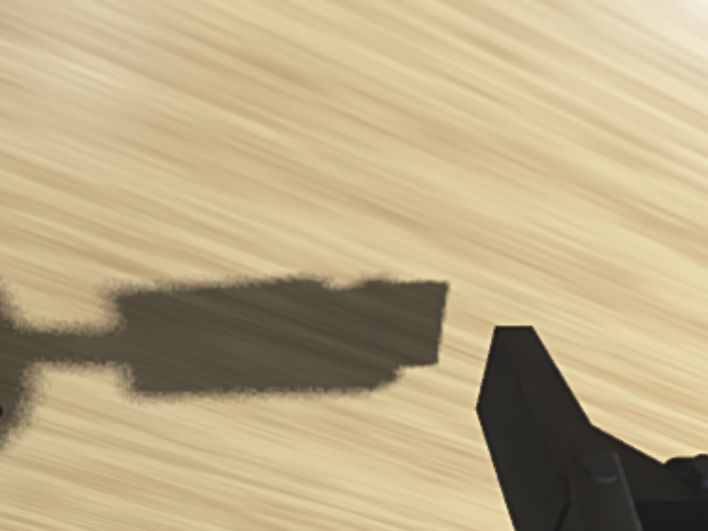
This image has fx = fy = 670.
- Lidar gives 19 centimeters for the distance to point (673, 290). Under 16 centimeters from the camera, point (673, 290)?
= no
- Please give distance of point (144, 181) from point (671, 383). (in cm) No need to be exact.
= 16
